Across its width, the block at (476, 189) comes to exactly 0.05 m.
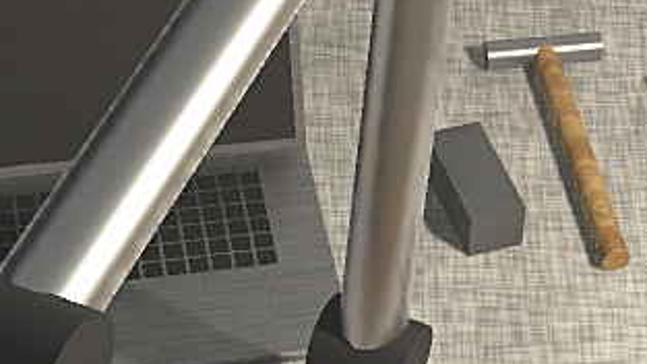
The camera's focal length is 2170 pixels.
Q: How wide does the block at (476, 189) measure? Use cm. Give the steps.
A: True size = 5.0 cm (from the question)
Answer: 5.0 cm
